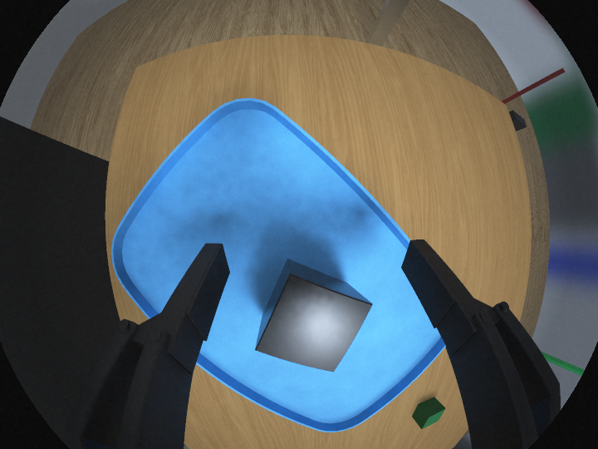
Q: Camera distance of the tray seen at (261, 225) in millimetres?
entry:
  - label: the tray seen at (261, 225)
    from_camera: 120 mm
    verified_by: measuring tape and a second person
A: 120 mm
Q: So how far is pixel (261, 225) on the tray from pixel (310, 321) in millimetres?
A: 64 mm
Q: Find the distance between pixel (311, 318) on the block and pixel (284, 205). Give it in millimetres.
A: 68 mm
